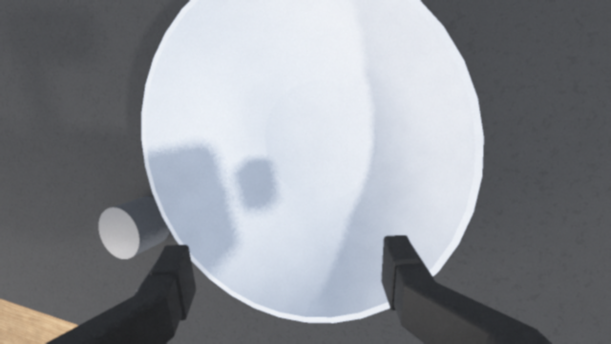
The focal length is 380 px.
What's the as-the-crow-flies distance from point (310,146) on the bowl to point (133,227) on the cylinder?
approx. 5.7 inches

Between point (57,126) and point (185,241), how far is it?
approx. 7.7 inches

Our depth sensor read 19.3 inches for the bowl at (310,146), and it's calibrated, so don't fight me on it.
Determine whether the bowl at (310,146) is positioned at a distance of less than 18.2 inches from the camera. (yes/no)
no

